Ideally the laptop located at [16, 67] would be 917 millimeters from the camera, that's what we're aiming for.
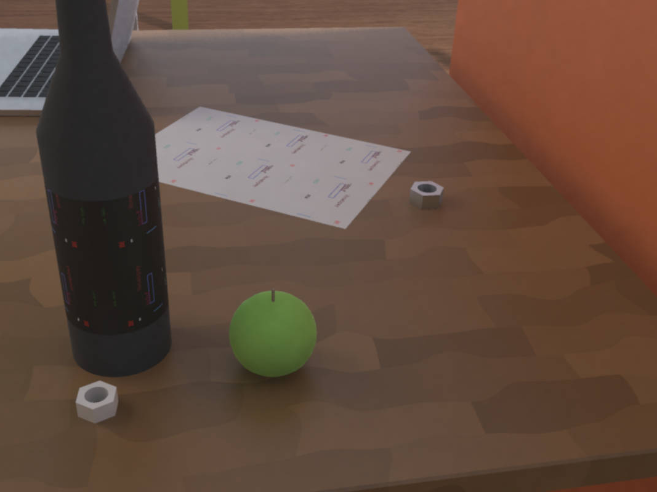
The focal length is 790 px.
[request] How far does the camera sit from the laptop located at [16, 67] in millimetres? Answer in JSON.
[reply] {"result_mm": 1115}
